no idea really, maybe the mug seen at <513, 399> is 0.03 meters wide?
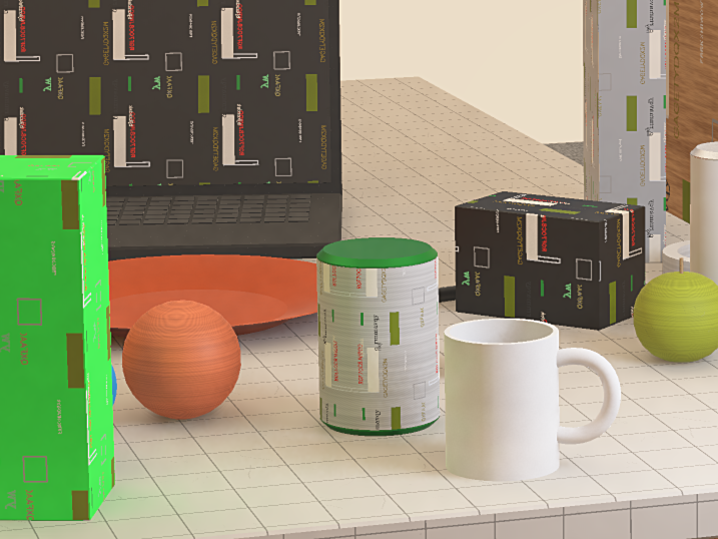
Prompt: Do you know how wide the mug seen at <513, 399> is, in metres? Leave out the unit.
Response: 0.1

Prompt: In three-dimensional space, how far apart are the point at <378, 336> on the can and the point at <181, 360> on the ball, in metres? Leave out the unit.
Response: 0.12

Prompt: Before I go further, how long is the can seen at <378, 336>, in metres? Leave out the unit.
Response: 0.12

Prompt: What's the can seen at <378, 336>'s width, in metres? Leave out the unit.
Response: 0.07

